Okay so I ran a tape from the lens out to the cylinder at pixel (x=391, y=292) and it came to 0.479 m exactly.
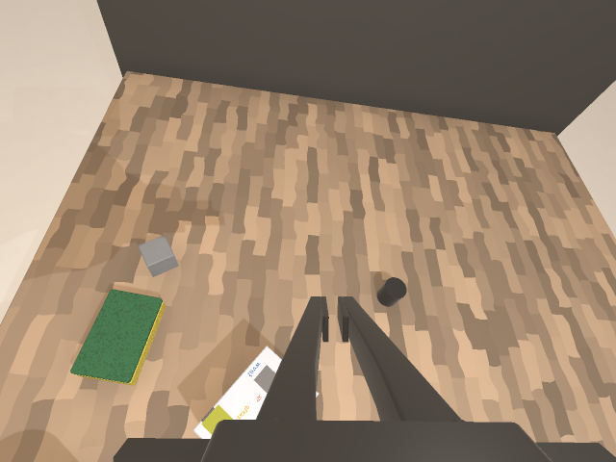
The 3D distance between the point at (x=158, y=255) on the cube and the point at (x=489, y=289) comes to 0.525 m.
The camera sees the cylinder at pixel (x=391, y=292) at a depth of 0.479 m.
